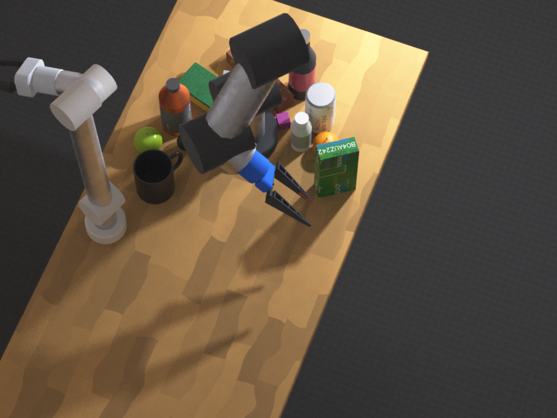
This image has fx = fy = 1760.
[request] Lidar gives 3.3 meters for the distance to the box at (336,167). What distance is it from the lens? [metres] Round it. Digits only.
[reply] 3.3
